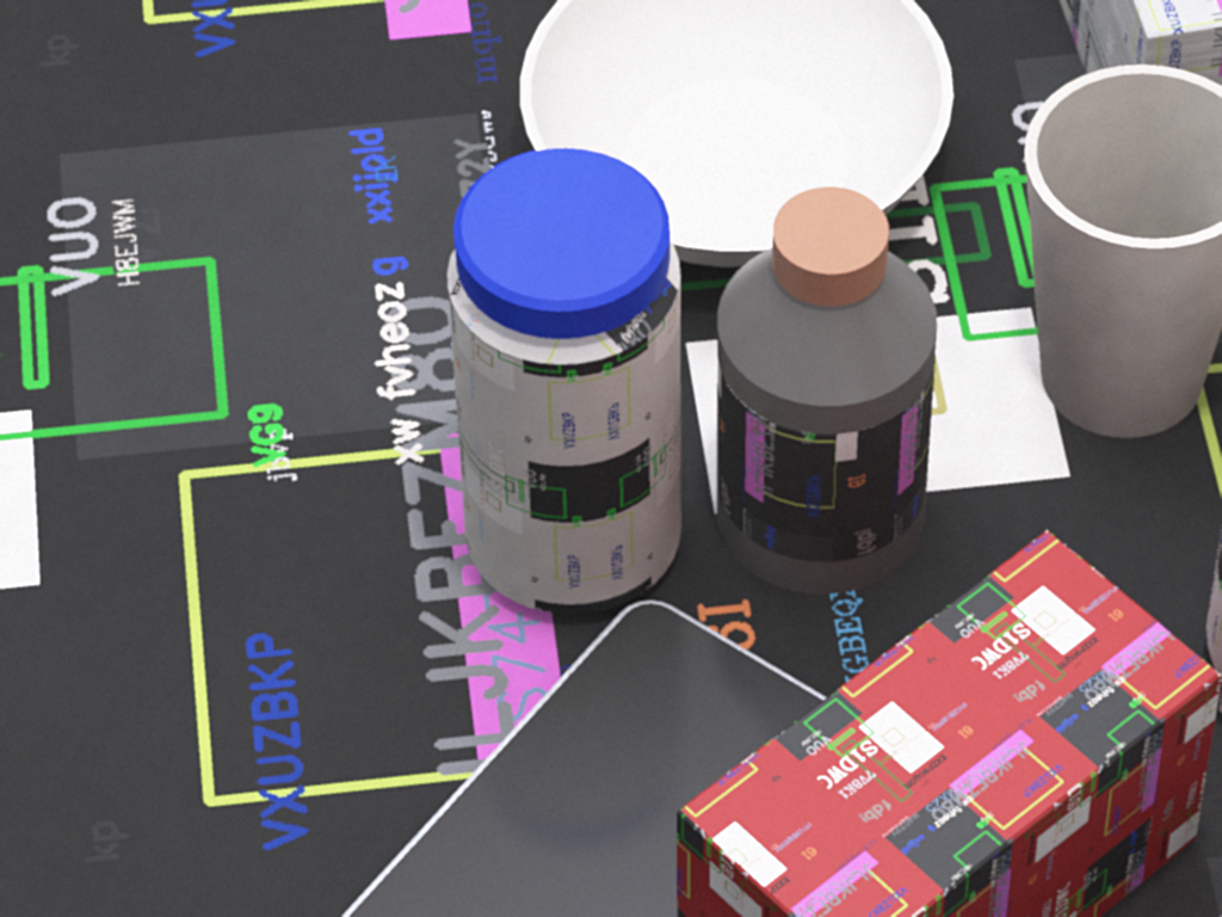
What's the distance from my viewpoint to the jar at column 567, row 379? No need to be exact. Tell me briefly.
Approximately 114 cm.

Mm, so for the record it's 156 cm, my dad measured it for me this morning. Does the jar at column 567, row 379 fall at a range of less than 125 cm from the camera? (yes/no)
no

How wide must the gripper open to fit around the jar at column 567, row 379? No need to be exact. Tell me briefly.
8 cm wide.

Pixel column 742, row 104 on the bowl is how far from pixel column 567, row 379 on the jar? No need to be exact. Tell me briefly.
30 cm

